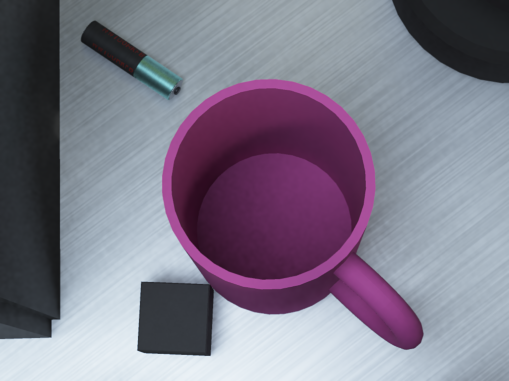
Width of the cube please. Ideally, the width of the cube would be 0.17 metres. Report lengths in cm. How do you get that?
Distance ≈ 50.3 cm
Edges: (139, 317), (212, 320)
Size in pixels = √((212 − 139)² + (320 − 317)²) = 73 px
Focal length ≈ 1330 px
Actual size = distance × size in pixels ÷ focal length = 50.3 × 73 ÷ 1330 = 2.8 cm
